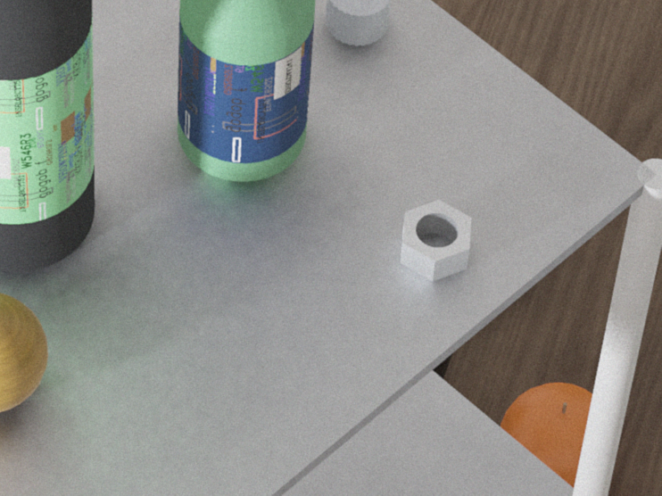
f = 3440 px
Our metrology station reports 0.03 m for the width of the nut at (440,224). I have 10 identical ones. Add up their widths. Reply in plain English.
That would be 0.3 m.
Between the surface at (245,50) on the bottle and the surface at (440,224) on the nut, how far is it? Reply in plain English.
Going straight from the surface at (440,224) on the nut to the surface at (245,50) on the bottle covers 0.13 m.
